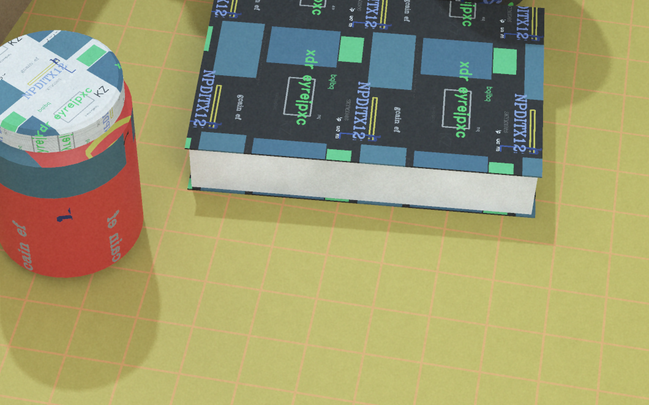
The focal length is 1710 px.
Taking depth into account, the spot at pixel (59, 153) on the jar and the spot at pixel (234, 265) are 12.1 centimetres apart.
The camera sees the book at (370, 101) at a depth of 88.4 centimetres.
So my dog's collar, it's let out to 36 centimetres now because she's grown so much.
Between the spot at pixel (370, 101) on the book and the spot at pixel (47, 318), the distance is 20 centimetres.
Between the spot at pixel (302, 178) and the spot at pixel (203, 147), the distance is 5.4 centimetres.
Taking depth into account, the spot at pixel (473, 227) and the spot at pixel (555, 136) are 7.9 centimetres apart.
